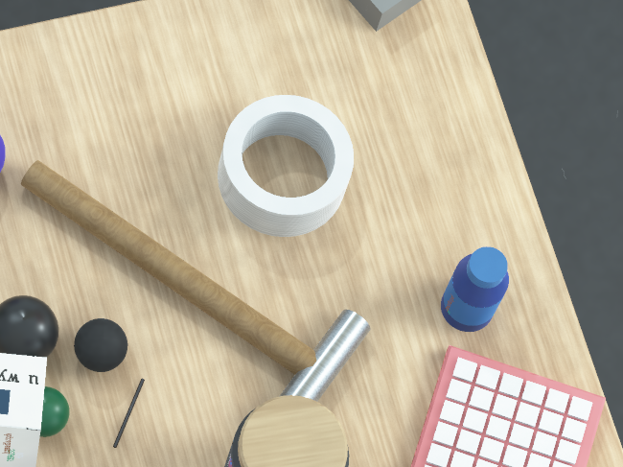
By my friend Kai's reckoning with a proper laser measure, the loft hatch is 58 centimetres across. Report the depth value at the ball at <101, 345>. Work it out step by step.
True span ~ 4.2 cm
Edges: (74, 345), (126, 345)
Span in pixels = 126 - 74 = 52 px
Focal length ~ 2960 px
Distance = focal length * true span / span in pixels = 2960 * 4.2 / 52 = 239.1 cm
